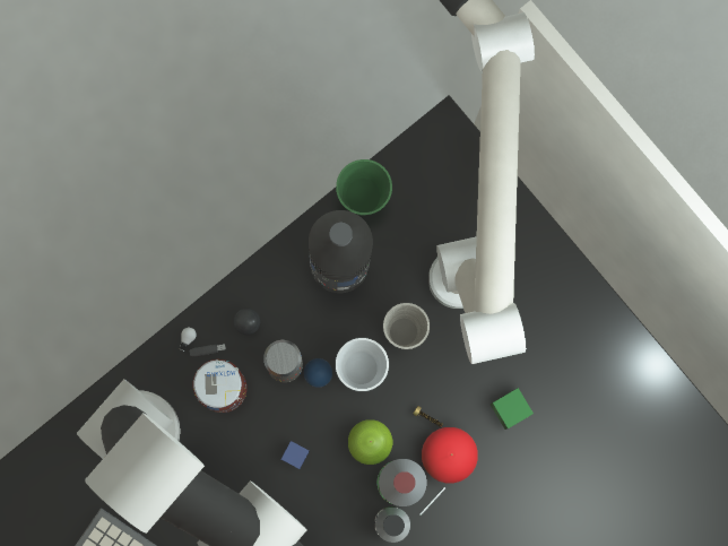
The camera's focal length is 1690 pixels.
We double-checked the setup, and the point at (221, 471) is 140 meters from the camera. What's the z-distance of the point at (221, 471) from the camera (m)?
That 140 meters doesn't fit this picture. I'd estimate 2.49 meters.

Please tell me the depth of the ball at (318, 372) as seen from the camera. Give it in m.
2.47 meters

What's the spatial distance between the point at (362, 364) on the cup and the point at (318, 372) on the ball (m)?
0.08 meters

